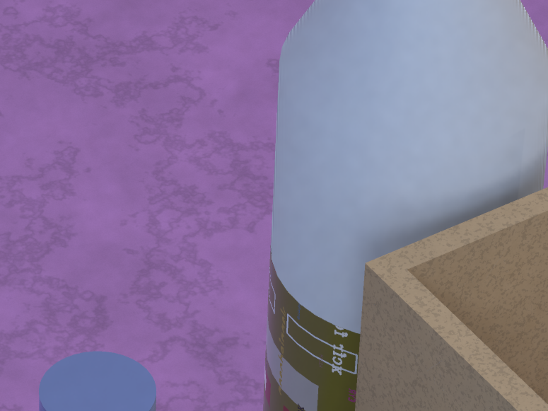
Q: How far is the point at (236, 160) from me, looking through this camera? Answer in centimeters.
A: 252.3 centimeters from the camera.
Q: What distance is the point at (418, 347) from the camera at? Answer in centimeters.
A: It's roughly 104.2 centimeters from the lens.
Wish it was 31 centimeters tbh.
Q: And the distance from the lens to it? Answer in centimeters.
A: It's roughly 104.2 centimeters from the lens.
